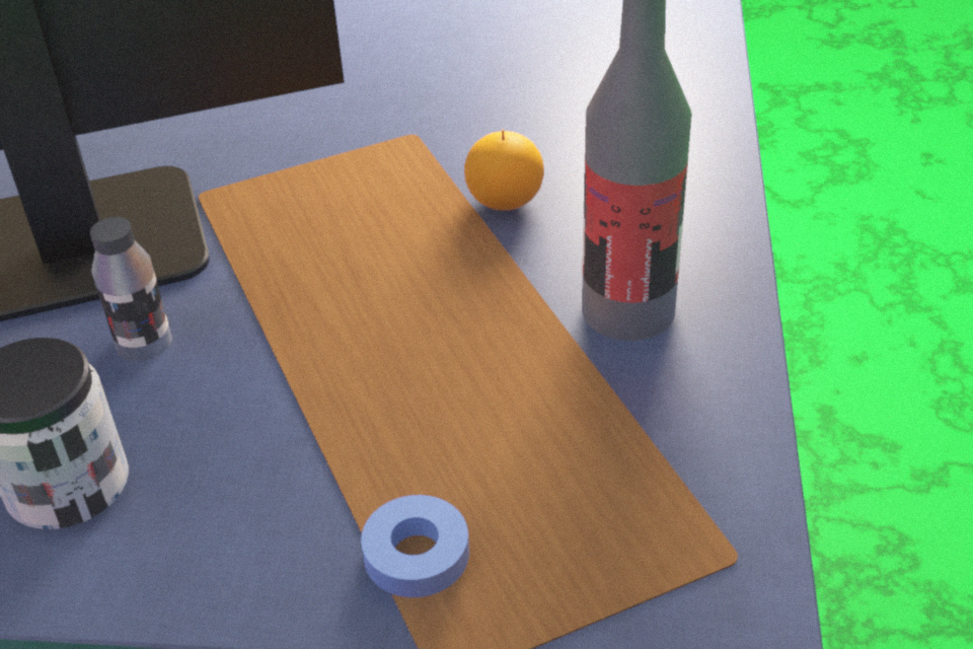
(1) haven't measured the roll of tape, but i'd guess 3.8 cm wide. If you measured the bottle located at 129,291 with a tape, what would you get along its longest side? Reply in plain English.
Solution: I'd put the bottle located at 129,291 at 11.9 cm.
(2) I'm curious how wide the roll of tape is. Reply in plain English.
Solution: I'd say 6.9 cm.
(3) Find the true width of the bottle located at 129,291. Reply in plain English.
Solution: 4.4 cm, roughly.
